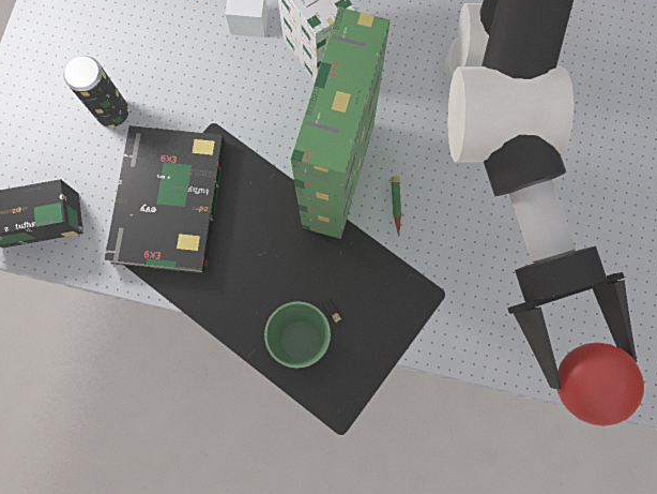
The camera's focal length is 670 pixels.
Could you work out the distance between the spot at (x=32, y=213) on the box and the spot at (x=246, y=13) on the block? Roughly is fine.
17in
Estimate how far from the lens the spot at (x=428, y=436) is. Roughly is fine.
62in
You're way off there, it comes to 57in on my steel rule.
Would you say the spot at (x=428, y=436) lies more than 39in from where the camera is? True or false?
true
